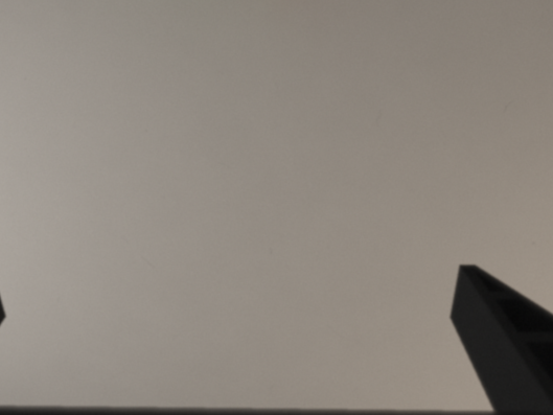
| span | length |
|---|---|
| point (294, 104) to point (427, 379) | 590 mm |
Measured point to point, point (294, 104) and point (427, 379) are 590 mm apart.
